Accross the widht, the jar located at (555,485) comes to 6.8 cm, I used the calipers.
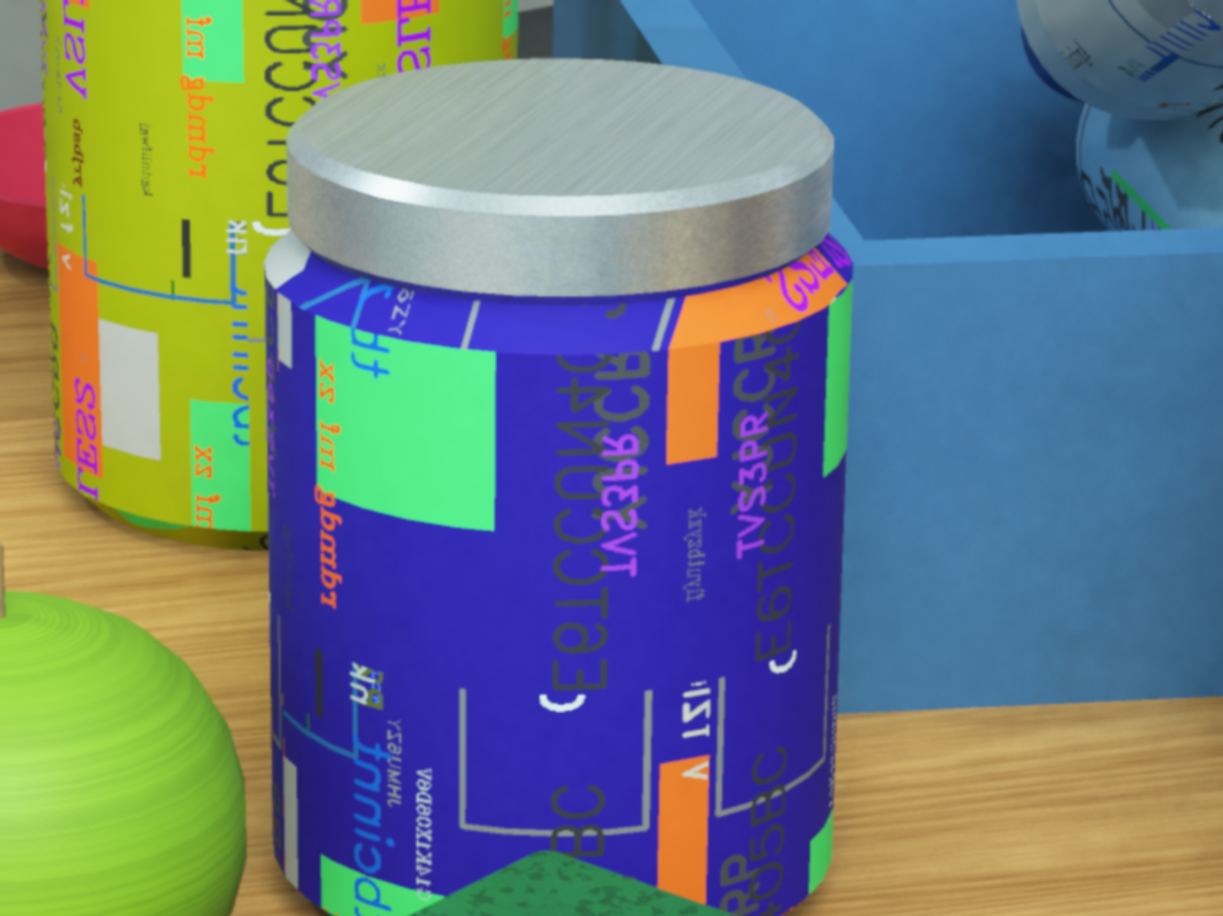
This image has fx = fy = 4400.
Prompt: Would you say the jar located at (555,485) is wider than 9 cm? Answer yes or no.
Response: No.

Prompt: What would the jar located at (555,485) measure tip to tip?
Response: 10 cm.

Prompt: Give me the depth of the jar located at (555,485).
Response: 49.6 cm.

